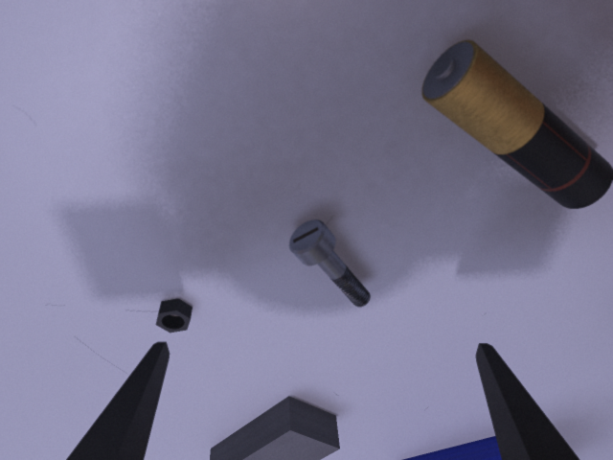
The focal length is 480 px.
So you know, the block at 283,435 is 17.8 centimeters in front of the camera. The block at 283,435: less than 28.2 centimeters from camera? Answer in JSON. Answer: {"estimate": true}
